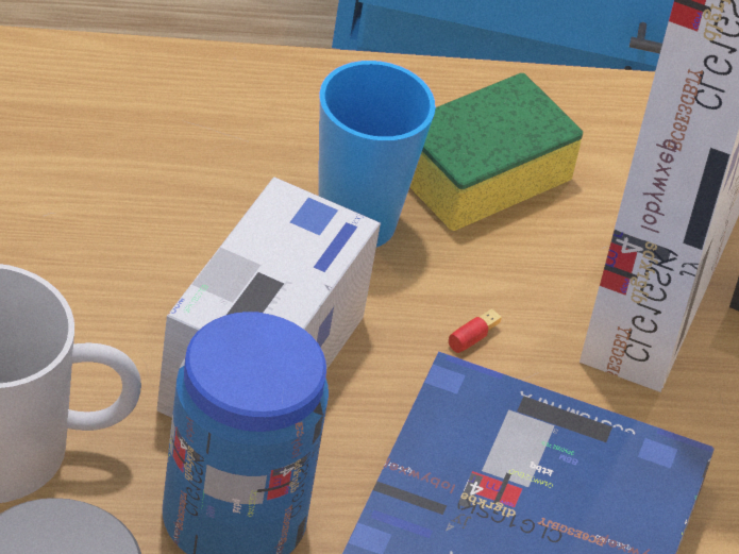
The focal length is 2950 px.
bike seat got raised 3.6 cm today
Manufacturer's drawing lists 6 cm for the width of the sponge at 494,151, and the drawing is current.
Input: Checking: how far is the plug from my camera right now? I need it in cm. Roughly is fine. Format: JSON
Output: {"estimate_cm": 141}
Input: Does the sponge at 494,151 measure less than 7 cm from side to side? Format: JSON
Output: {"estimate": true}
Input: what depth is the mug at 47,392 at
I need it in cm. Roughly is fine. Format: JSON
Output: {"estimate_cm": 127}
